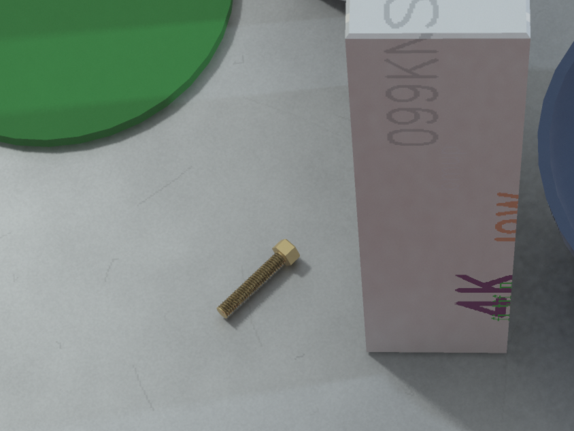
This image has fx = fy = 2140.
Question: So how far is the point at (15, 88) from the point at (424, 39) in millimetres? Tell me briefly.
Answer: approx 206 millimeters

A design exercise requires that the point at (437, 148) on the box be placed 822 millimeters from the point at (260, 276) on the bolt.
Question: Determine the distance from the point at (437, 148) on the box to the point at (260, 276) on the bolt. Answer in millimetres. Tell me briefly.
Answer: Roughly 118 millimeters.

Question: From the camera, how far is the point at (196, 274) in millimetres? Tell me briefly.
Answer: About 577 millimeters from the camera.

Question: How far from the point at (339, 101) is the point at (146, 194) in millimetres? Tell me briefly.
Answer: Approximately 60 millimeters.

